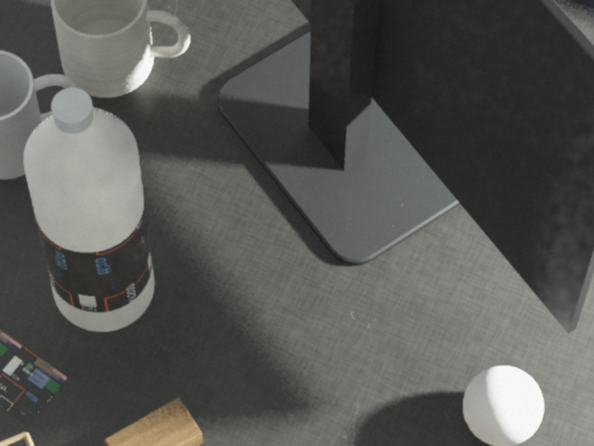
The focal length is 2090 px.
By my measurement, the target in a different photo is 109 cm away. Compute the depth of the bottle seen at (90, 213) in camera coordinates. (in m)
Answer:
Maybe 1.59 m.
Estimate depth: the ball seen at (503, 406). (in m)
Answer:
Close to 1.69 m.
